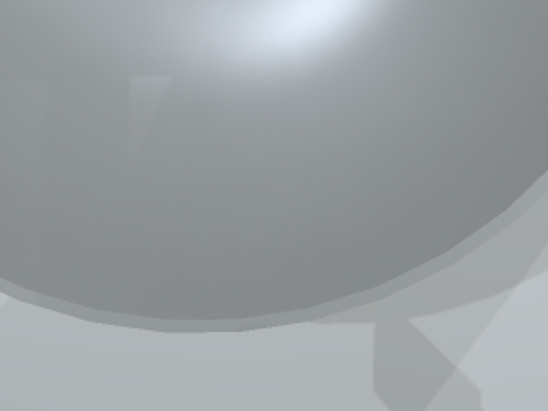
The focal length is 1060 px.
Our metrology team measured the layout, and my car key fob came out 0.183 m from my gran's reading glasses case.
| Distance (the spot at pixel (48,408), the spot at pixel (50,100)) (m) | 0.104 |
